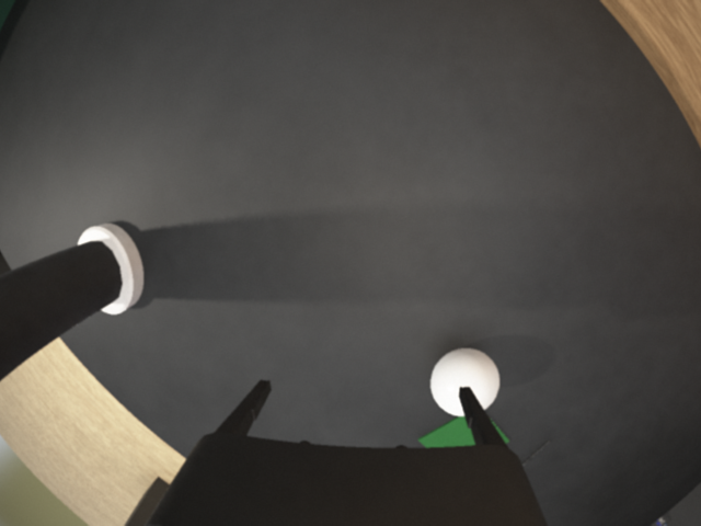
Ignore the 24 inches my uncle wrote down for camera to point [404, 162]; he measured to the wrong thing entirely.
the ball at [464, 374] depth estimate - 9.1 inches.
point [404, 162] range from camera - 9.5 inches.
